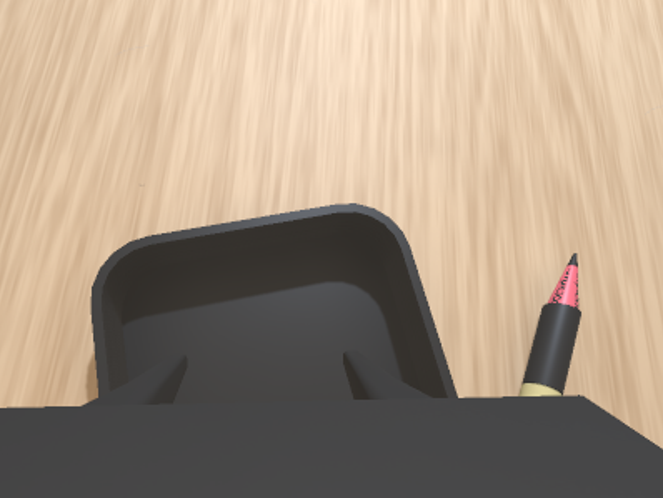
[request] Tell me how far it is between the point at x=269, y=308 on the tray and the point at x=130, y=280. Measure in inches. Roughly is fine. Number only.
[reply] 3
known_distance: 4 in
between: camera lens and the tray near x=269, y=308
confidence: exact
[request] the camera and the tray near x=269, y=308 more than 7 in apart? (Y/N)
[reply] N.
